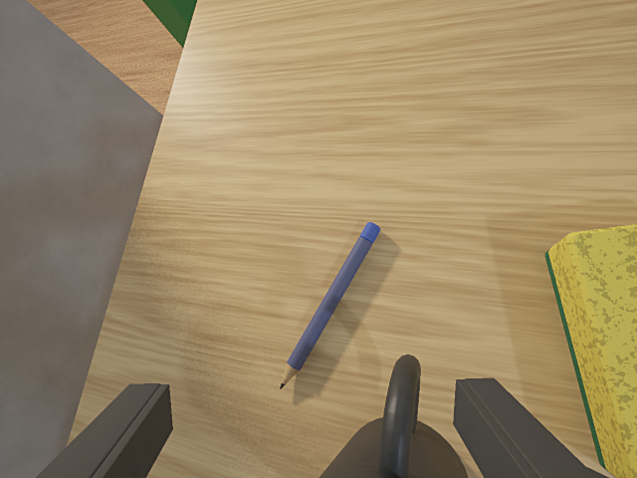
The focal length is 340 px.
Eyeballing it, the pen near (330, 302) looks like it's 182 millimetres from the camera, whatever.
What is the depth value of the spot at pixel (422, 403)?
195 millimetres.
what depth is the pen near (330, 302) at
217 millimetres.
